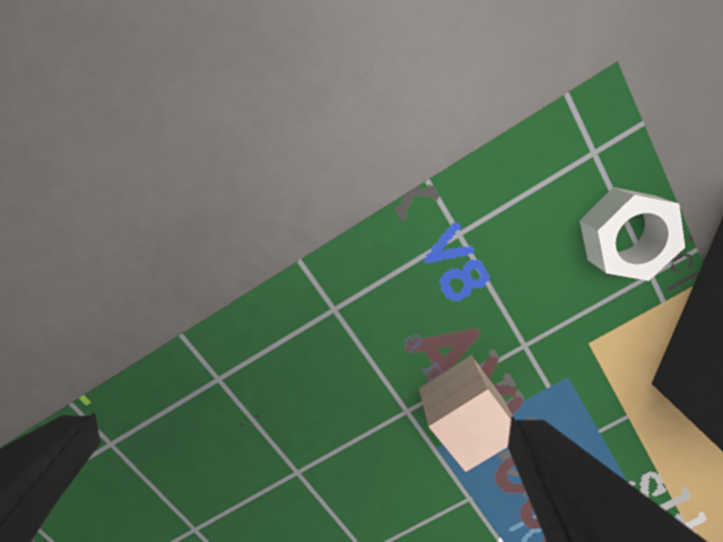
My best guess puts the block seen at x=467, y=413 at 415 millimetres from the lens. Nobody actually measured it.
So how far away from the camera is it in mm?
172 millimetres.
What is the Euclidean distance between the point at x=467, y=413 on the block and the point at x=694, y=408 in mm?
77 millimetres.
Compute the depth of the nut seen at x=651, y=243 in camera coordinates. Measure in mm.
173 millimetres.
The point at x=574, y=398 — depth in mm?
199 millimetres.
